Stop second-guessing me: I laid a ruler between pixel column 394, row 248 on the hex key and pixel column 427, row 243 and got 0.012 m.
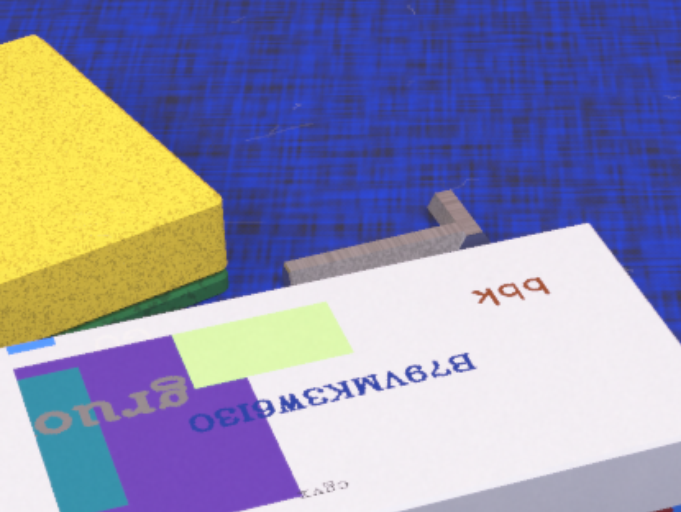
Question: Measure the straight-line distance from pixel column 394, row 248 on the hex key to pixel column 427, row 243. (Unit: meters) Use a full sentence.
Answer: As the crow flies, pixel column 394, row 248 on the hex key to pixel column 427, row 243 is 0.012 m.

